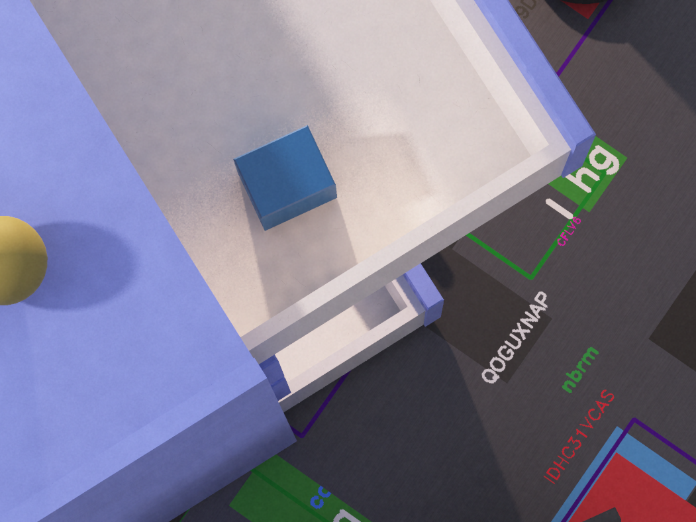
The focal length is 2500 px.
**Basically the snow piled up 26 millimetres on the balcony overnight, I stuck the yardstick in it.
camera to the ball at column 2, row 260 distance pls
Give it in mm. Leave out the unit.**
1177

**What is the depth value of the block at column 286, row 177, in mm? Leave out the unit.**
1286

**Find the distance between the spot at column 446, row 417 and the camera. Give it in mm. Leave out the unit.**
1640

